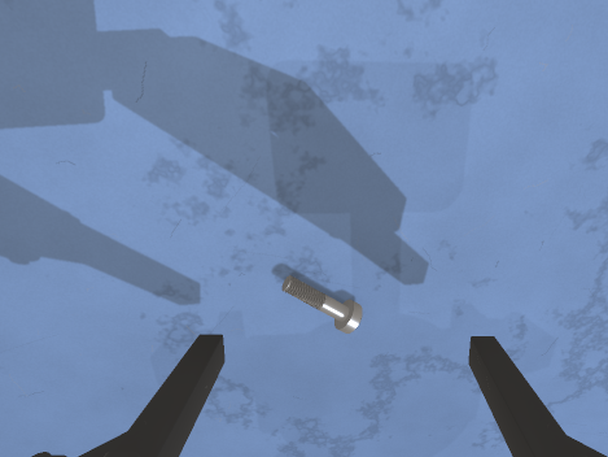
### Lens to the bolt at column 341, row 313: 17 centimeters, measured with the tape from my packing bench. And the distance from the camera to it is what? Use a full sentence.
The depth of the bolt at column 341, row 313 is 17 centimeters.

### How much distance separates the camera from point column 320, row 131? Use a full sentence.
The camera sees point column 320, row 131 at a depth of 13.9 centimeters.

